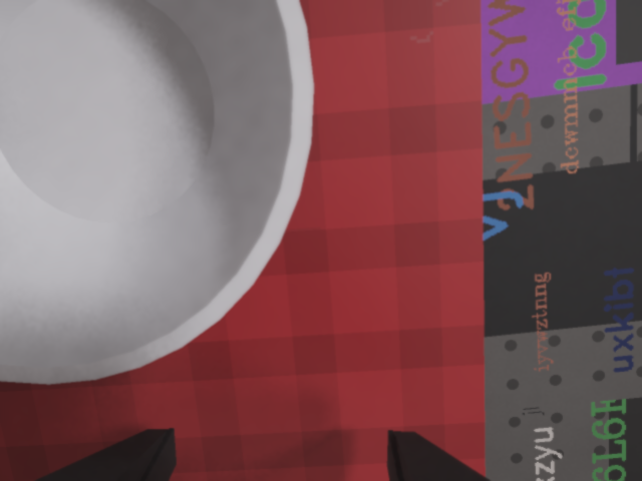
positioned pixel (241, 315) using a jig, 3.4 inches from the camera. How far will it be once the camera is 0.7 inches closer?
That comes to 2.7 inches.
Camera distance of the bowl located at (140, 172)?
Seen from the camera, the bowl located at (140, 172) lies at a depth of 3.1 inches.
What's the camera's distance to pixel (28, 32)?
The camera sees pixel (28, 32) at a depth of 2.9 inches.
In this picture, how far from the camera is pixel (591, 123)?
Measured from the camera, pixel (591, 123) is 3.1 inches away.
